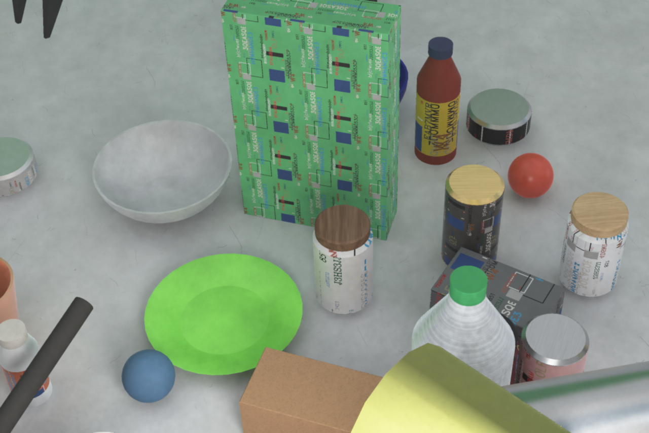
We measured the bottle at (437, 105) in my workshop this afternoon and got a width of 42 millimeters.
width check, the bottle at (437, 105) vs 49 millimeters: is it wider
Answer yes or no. No
